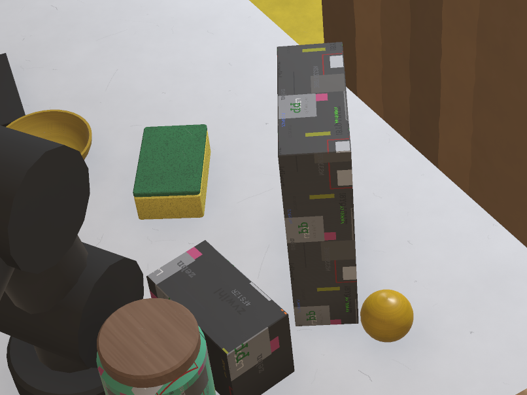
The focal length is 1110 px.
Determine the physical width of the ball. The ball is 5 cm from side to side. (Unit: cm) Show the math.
Physical size = 5.0 cm (given)
Answer: 5.0 cm
